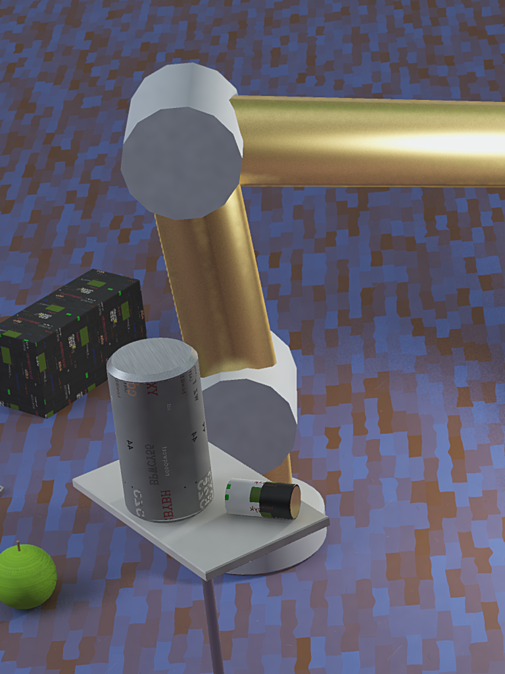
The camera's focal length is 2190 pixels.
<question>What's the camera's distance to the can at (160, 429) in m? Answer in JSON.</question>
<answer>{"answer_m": 1.56}</answer>
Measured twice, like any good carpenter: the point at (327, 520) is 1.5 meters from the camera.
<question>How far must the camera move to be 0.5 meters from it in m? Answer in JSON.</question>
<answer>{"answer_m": 1}</answer>
